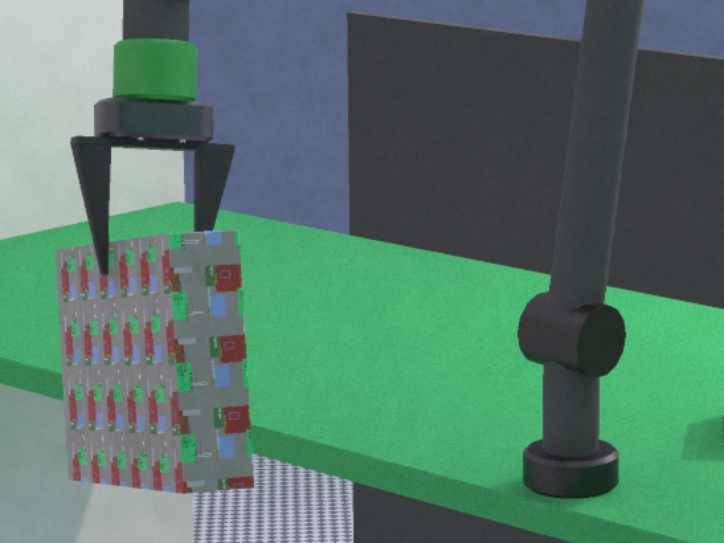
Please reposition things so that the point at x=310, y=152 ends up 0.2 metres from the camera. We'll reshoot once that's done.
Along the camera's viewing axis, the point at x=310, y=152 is 5.9 metres out.
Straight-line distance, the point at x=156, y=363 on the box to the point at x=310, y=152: 3.9 metres.
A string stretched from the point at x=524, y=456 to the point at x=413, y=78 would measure 1.5 metres.
